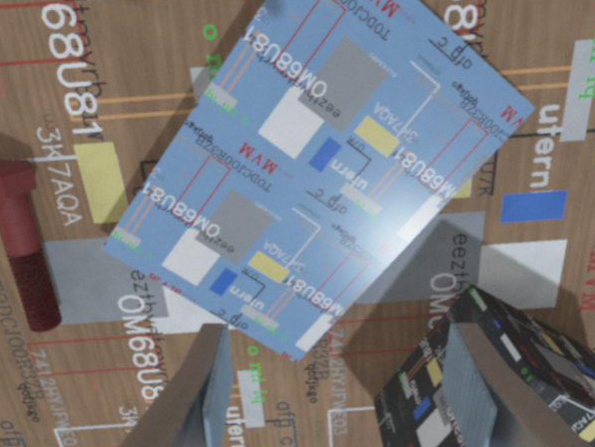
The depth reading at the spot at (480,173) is 29cm.
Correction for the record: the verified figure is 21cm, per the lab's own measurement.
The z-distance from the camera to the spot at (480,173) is 21cm.
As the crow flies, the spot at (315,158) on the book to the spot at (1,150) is 14cm.
